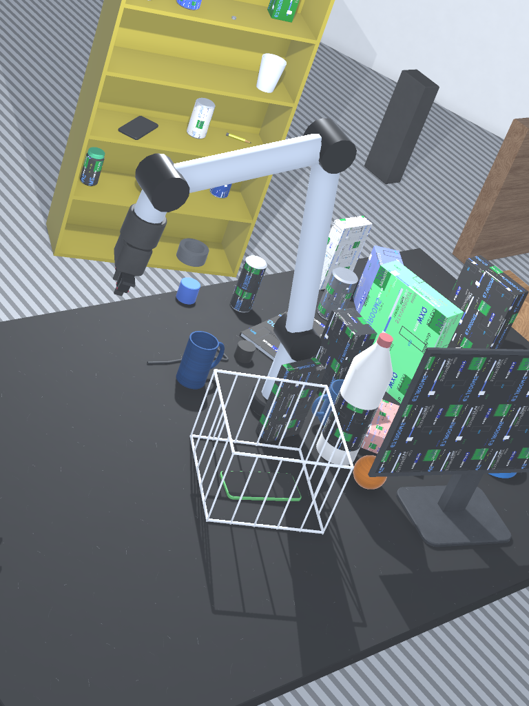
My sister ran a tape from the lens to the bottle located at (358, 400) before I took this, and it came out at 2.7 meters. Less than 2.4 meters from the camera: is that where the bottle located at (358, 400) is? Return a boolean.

False

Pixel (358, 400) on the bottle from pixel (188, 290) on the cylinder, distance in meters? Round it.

0.6

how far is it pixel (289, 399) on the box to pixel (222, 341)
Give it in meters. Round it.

0.3

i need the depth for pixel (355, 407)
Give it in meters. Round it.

2.7

